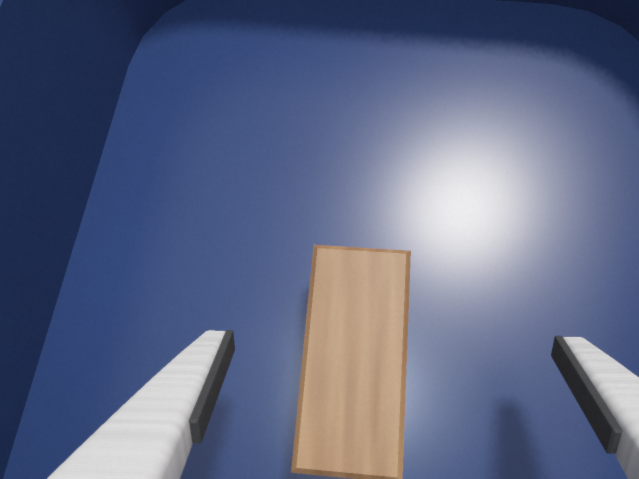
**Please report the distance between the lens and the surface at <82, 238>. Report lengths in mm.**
184

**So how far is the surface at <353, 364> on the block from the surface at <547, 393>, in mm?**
65

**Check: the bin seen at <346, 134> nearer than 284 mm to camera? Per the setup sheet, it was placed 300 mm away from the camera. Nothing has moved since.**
no

